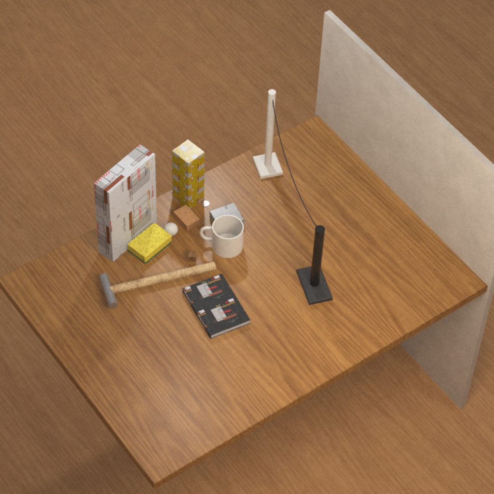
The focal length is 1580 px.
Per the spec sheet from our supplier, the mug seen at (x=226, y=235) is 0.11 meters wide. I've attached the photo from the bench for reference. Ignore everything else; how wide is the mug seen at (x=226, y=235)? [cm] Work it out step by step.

True size ≈ 11.0 cm (as stated)
No estimate is needed, so the answer is 11.0 cm.
